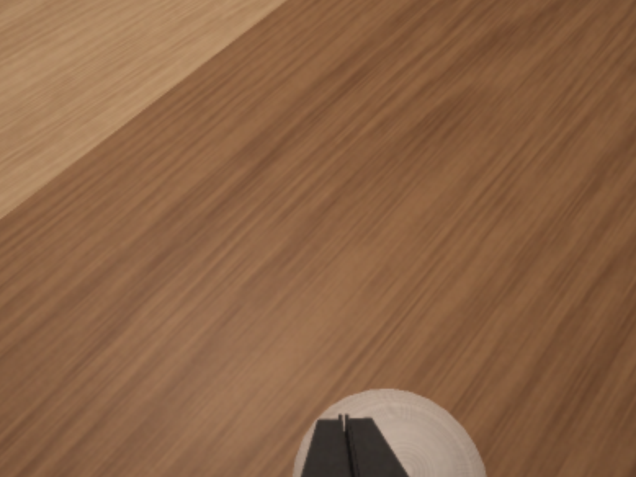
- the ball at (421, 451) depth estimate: 16.2 cm
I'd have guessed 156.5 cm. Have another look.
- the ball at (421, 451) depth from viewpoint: 16.2 cm
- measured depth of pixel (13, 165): 26.6 cm
